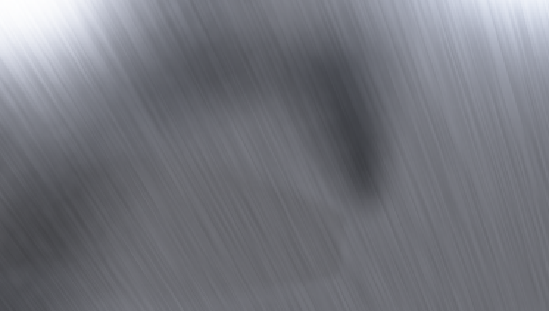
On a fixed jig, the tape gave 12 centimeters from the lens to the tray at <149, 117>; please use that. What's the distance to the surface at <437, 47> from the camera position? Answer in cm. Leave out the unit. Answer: 12.4
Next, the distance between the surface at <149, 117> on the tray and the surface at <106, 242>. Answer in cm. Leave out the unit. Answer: 2.9
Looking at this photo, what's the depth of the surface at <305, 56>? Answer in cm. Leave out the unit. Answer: 12
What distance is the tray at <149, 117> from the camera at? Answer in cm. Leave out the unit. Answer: 12
